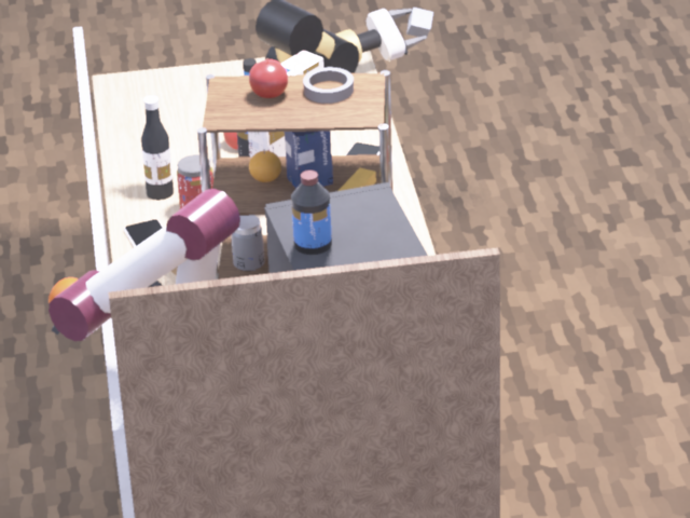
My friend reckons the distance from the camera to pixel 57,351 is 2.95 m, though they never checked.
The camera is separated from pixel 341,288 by 3.96 m.
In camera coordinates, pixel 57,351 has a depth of 5.52 m.
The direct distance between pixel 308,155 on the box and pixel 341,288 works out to 0.61 m.
